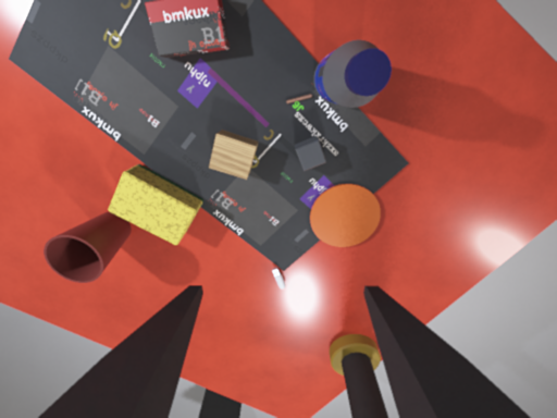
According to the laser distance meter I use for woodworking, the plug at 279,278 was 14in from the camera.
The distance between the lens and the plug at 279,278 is 14in.
